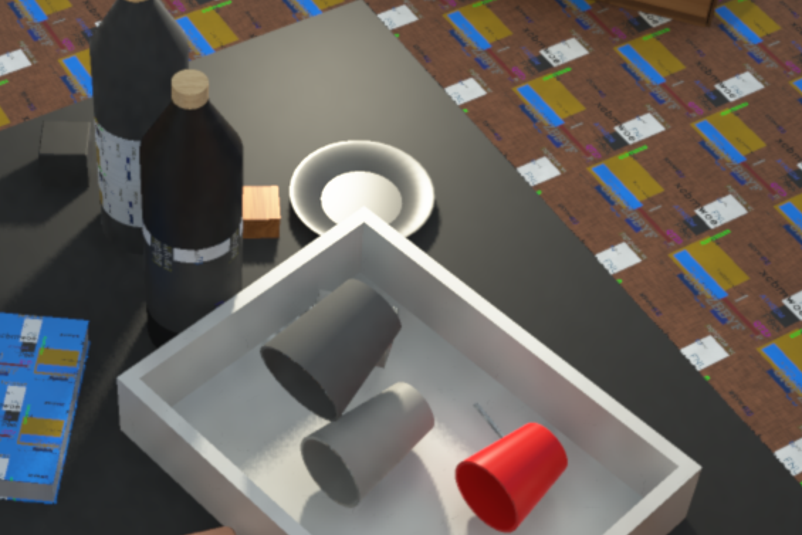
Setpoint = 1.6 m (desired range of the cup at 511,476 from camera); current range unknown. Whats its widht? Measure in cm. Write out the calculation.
Depth ≈ 155.0 cm
Edges: (487, 447), (540, 500)
Span in the image = √((540 - 487)² + (500 - 447)²) = 75 px
Focal length ≈ 1850 px
Actual span = depth · span in the image / focal length = 155.0 · 75 / 1850 = 6.3 cm
